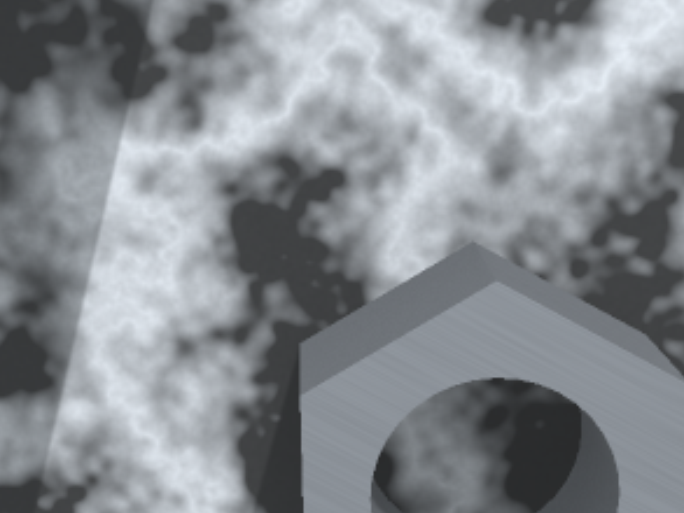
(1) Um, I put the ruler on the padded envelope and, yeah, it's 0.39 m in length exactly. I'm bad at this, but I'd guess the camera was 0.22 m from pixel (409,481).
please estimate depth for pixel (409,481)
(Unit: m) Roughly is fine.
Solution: 0.17 m
